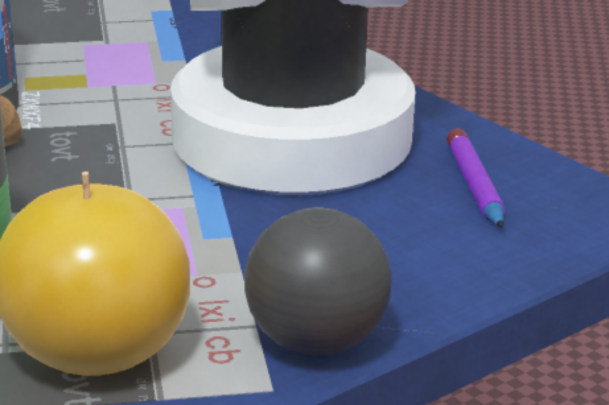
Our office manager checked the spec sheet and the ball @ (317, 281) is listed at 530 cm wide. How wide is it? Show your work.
530 cm can't be right, so I'll go by the picture.
Distance ≈ 53.8 cm
Edge pixels: (245, 282), (390, 282)
Size in pixels = 390 - 245 = 145 px
Focal length ≈ 1430 px
Real size = distance * size in pixels / focal length = 53.8 * 145 / 1430 = 5.5 cm
